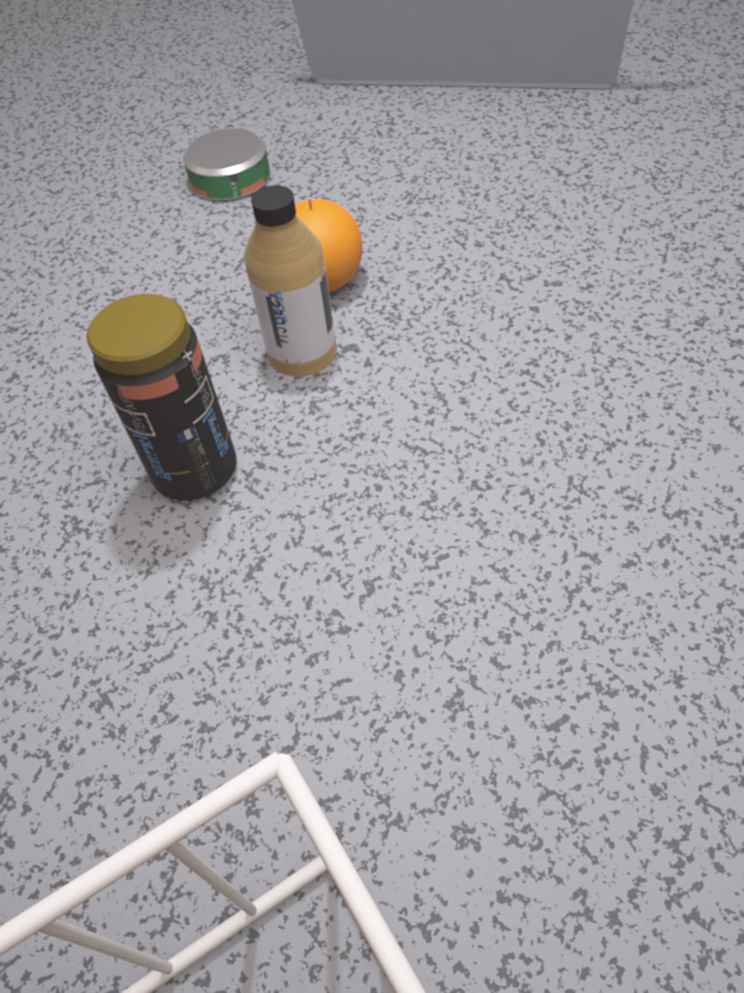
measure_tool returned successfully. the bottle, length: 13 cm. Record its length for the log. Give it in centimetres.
13 cm
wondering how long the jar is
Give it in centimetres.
13 cm
